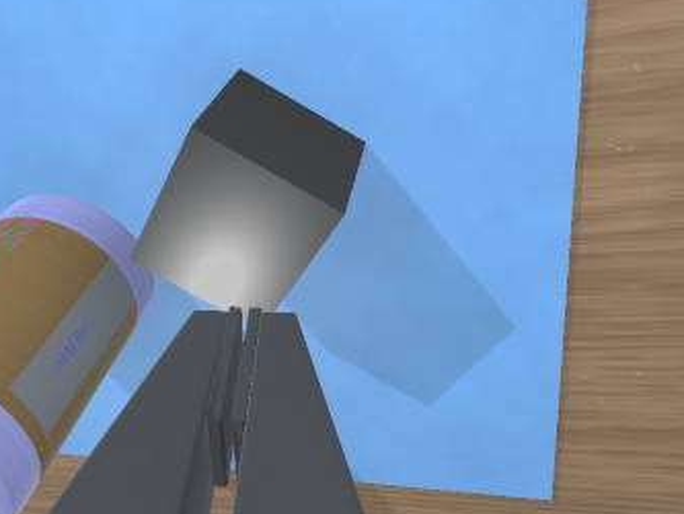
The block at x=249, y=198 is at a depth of 16 centimeters.
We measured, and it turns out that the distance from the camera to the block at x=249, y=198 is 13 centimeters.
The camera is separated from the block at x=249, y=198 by 13 centimeters.
